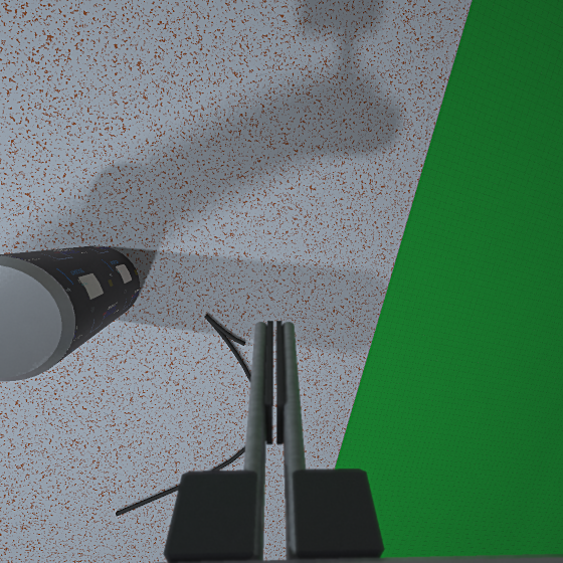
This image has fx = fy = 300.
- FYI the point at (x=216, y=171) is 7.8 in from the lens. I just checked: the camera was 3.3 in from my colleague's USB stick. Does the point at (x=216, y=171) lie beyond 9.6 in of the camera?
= no
